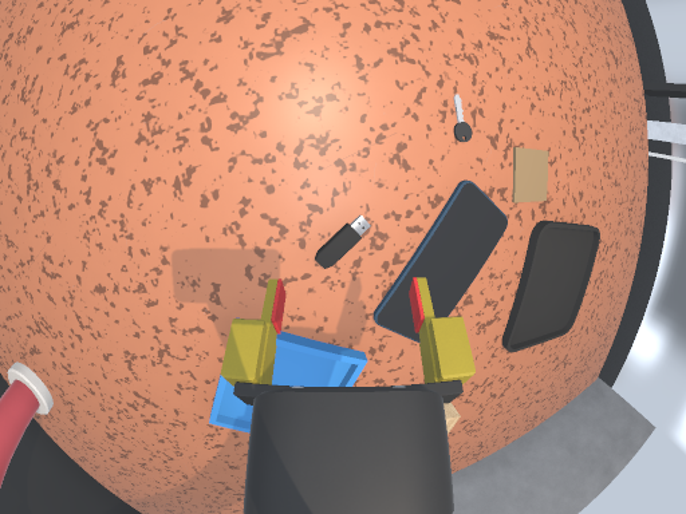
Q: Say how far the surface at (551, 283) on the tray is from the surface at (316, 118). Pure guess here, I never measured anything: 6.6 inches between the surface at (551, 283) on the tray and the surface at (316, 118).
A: Close to 13.9 inches.
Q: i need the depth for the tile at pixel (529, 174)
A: Around 9.7 inches.
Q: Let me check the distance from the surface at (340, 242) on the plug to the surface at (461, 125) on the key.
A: Around 5.9 inches.
